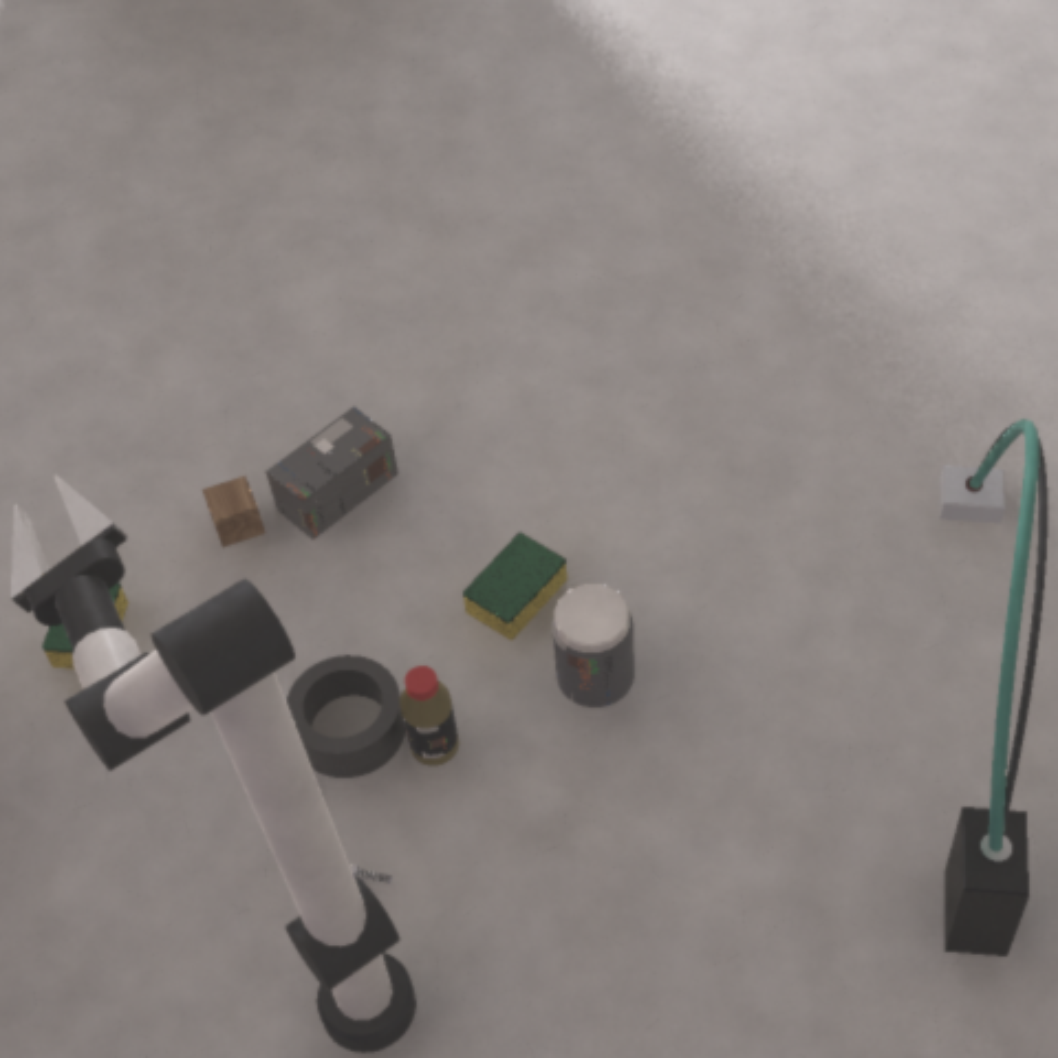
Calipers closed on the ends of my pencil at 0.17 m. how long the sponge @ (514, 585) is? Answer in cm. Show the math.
Depth ≈ 180.8 cm
Opposite edges: (481, 622), (548, 549)
Size in pixels = √((548 − 481)² + (622 − 549)²) = 99 px
Focal length ≈ 1790 px
Actual size = depth × size in pixels / focal length = 180.8 × 99 / 1790 = 10.0 cm
